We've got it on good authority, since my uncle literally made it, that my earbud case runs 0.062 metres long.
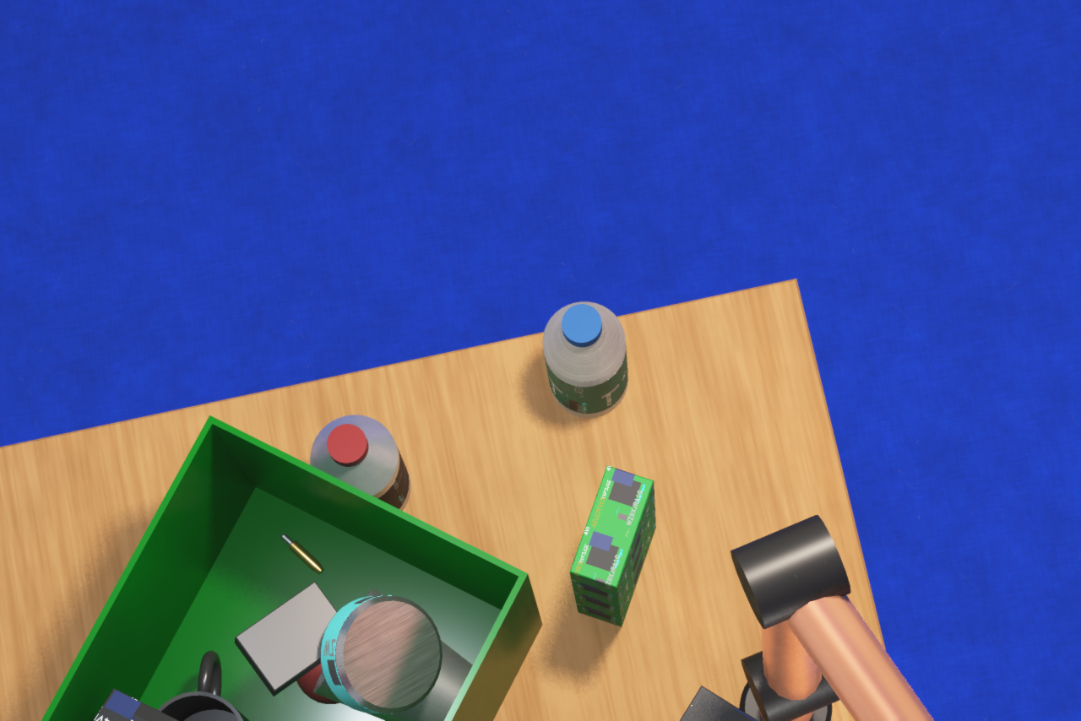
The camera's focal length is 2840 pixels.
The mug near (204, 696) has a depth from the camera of 2.2 metres.
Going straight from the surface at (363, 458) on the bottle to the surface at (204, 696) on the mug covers 0.2 metres.
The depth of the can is 2 metres.
